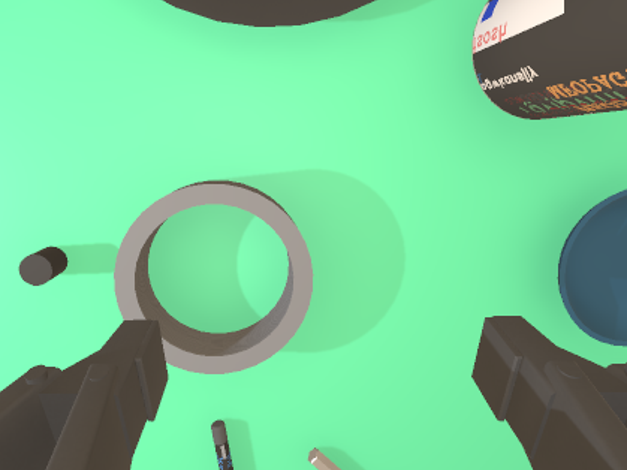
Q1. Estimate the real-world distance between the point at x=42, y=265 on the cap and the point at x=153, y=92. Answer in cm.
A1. 10.1 cm

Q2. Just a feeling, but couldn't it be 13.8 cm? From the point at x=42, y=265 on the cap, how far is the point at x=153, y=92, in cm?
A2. 10.1 cm

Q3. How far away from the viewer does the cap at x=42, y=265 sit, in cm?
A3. 16.8 cm

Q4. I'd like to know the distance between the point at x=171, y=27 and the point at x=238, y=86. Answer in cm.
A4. 4.3 cm

